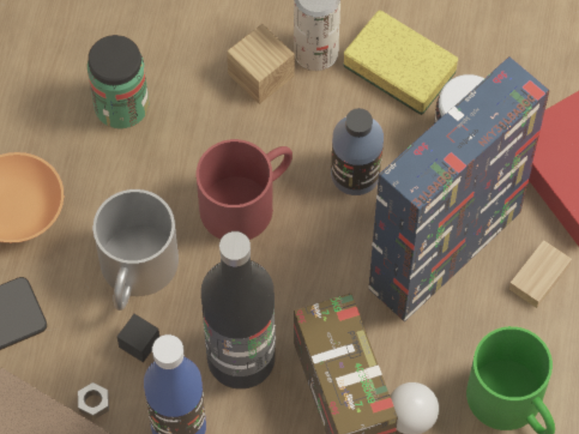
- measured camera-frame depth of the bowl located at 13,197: 2.4 m
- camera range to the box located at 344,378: 2.2 m
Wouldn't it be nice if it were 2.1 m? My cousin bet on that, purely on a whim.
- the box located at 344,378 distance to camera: 2.2 m
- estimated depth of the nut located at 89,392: 2.3 m
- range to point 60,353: 2.3 m
